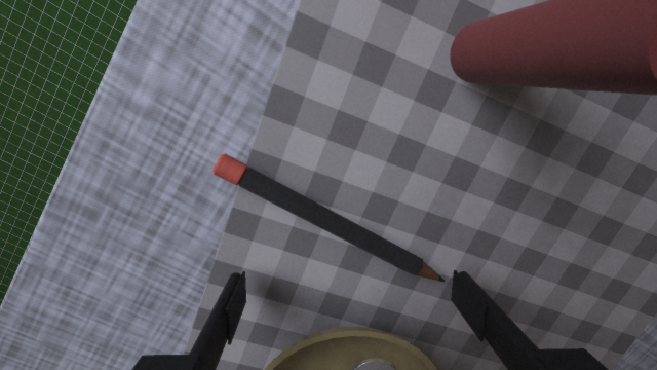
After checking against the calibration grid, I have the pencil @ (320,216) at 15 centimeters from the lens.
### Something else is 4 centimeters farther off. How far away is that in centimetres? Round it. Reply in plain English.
Going by the figure you gave, it's 19 centimeters.

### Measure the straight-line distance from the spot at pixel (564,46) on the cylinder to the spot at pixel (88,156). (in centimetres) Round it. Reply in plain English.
A string stretched from the spot at pixel (564,46) on the cylinder to the spot at pixel (88,156) would measure 17 centimeters.

